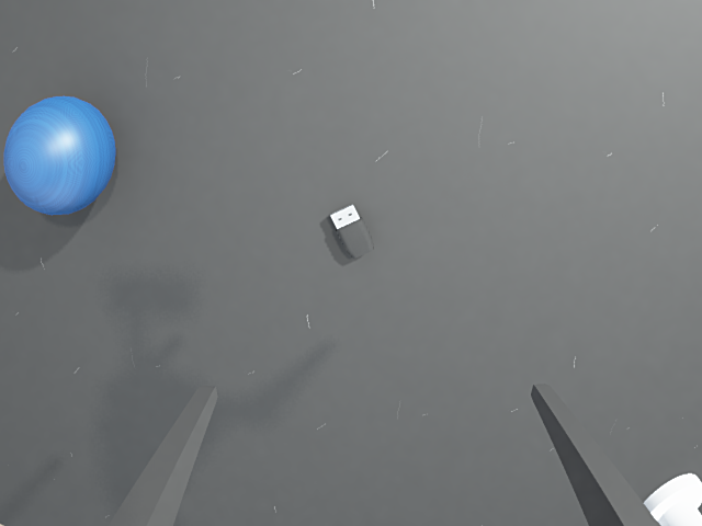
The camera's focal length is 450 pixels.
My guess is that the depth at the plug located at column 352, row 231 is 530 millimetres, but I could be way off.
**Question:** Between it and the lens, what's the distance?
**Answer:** 251 millimetres

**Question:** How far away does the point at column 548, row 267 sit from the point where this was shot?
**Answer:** 269 millimetres

